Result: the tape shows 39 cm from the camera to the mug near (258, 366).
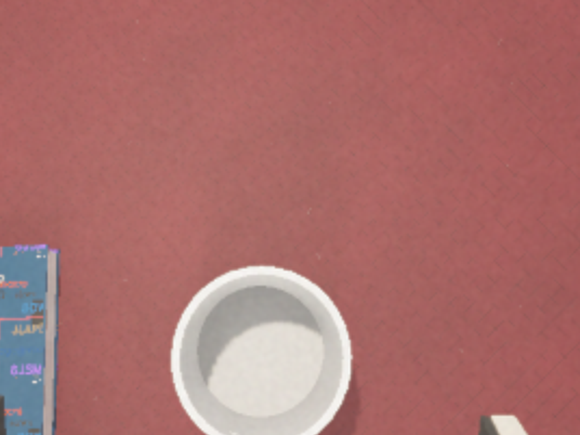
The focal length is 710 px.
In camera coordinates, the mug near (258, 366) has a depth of 39 cm.
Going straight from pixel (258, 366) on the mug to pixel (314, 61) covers 18 cm.
